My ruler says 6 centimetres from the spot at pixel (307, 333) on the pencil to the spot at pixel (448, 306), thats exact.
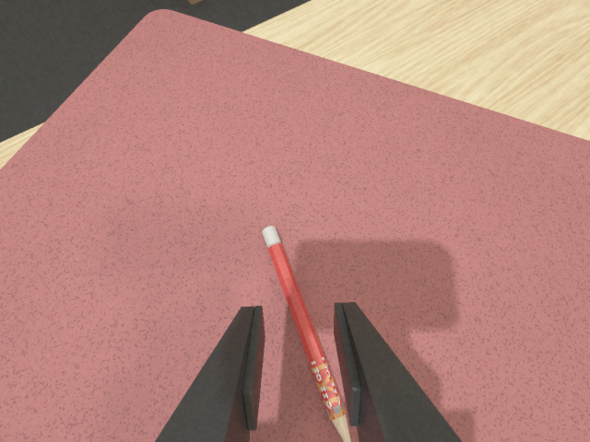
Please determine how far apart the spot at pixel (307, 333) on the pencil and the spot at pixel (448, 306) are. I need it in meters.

It comes to 0.06 m.

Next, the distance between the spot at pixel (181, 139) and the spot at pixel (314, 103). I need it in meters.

0.073 m

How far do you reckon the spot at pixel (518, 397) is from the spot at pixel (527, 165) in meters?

0.109 m

